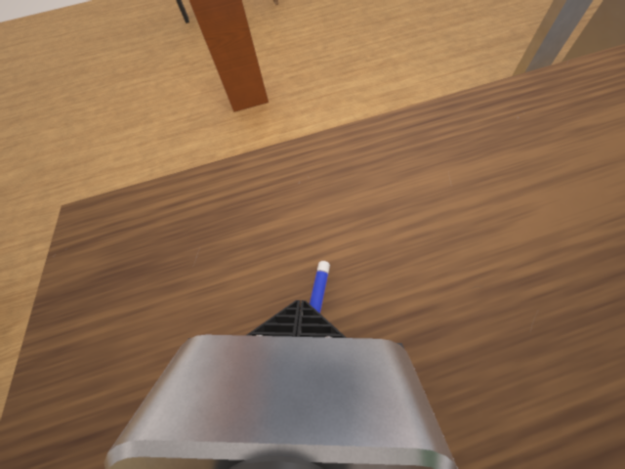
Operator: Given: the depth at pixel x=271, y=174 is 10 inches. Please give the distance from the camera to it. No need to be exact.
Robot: 10 inches
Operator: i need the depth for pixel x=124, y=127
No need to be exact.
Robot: 62 inches
